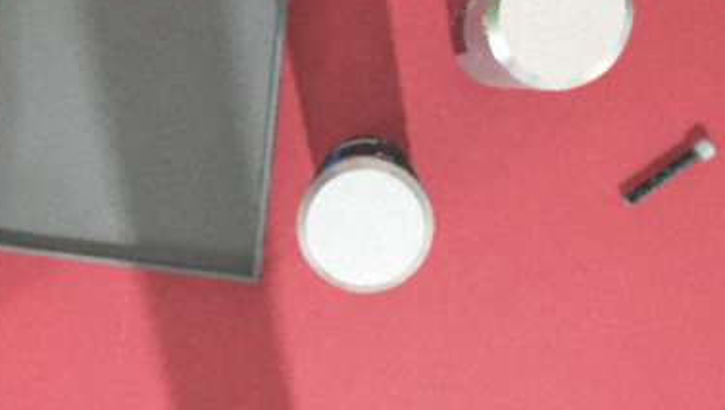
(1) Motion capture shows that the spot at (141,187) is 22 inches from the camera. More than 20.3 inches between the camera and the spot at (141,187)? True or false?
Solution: True
